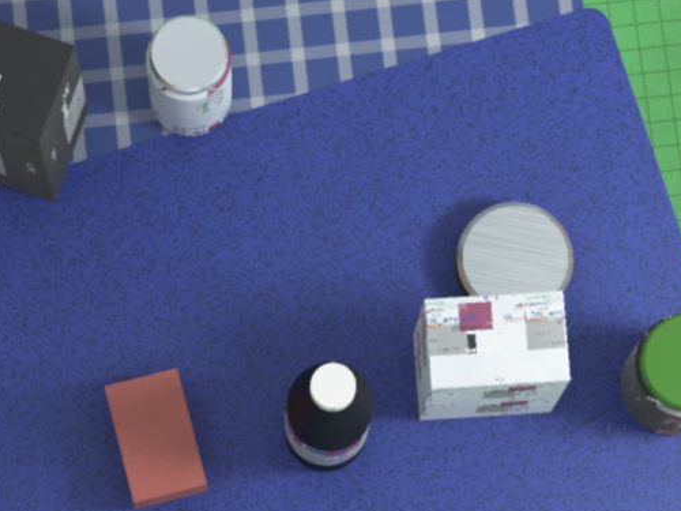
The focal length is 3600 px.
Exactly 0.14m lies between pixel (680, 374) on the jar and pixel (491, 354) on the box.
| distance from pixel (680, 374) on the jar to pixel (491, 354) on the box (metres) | 0.14 |
